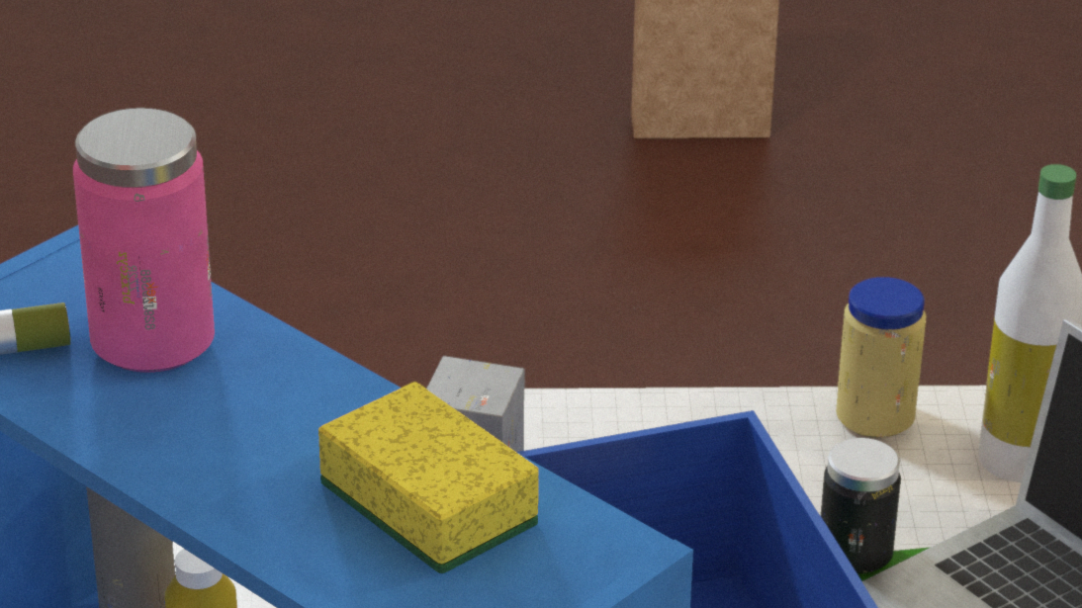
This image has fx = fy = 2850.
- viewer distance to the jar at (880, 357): 2.56 m
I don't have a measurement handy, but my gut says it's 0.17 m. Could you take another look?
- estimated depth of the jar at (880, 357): 2.56 m
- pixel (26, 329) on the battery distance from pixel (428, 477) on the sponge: 0.3 m
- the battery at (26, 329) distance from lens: 1.7 m
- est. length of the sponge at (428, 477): 0.12 m
